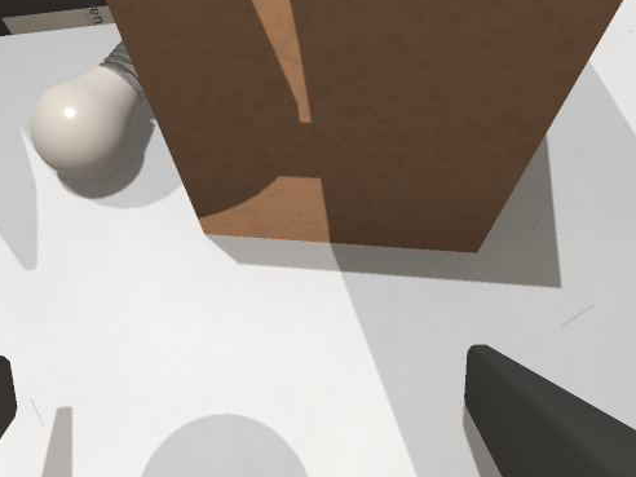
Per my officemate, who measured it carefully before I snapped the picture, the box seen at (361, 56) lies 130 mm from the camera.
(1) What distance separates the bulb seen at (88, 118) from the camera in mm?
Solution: 204 millimeters from the camera.
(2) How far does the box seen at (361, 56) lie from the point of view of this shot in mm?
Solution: It's 130 millimeters away.
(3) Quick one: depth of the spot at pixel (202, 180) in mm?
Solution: The camera is 183 millimeters from the spot at pixel (202, 180).
